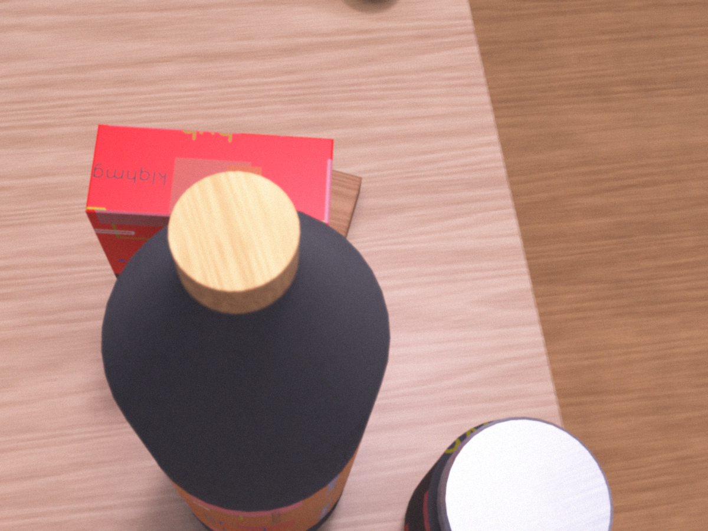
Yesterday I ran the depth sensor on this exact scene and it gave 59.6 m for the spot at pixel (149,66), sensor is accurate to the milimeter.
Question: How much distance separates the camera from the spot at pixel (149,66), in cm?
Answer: Roughly 59.6 centimetres. The 59.6 m figure must have the wrong number or unit.

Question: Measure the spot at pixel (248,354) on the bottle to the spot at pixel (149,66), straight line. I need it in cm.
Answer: roughly 39 centimetres

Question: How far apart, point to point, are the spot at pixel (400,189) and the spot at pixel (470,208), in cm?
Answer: Just about 4.3 centimetres.

